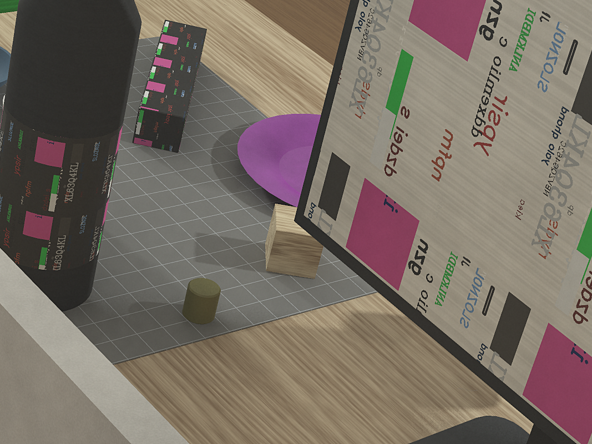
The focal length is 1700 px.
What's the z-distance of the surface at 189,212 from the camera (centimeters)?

145.4 centimetres.

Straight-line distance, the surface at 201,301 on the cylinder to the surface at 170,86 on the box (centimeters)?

31.6 centimetres.

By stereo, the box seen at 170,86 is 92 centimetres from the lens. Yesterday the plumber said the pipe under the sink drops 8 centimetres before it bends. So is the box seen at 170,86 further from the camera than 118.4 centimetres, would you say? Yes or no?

No.

